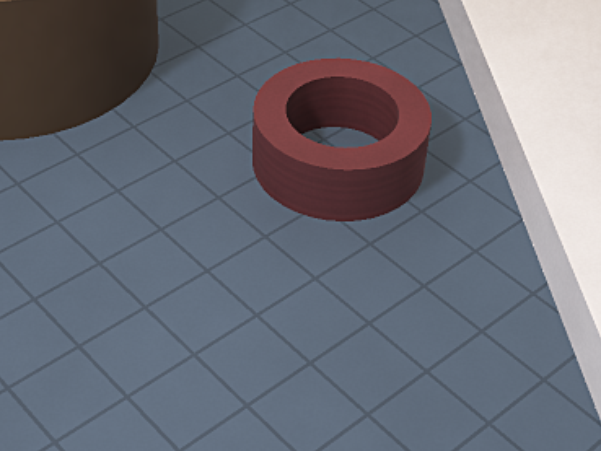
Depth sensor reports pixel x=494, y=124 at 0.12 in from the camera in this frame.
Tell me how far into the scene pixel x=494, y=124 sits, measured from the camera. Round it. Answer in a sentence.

I think there's been a mix-up: it looks like 14 in, not 0.12 in.

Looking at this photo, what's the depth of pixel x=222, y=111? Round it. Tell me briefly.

Around 14 in.

